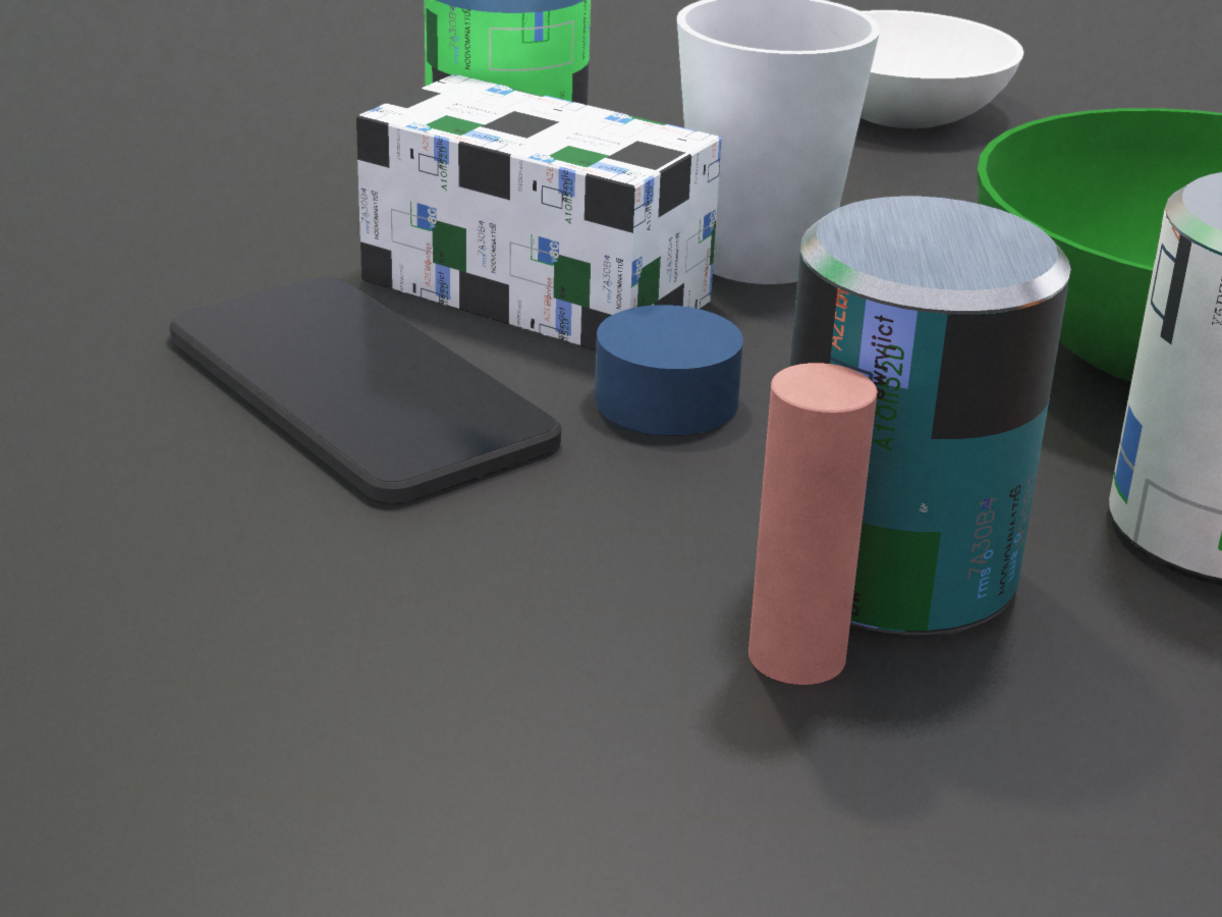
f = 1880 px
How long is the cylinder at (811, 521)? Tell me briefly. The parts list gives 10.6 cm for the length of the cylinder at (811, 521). You said it's 10.6 cm.
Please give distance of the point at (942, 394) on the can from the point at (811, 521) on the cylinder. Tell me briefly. Straight line: 5.7 cm.
